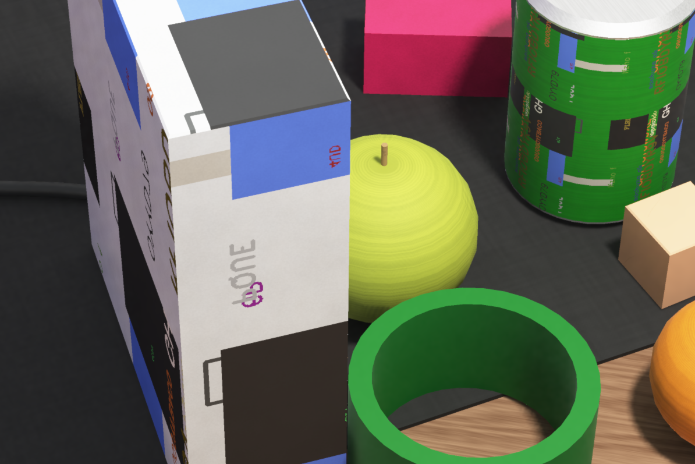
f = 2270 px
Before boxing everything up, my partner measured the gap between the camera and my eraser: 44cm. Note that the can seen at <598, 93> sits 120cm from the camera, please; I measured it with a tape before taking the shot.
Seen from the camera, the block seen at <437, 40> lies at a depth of 132cm.
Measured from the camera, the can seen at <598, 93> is 120cm away.
